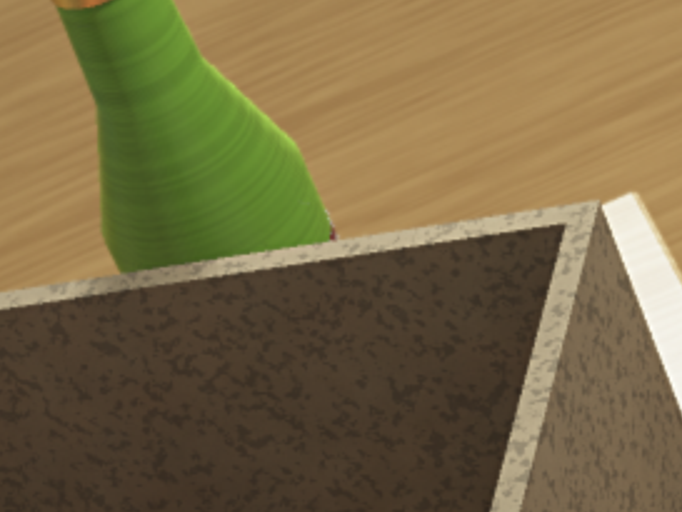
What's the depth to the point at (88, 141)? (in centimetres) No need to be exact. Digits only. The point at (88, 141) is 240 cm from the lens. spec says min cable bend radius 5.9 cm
240
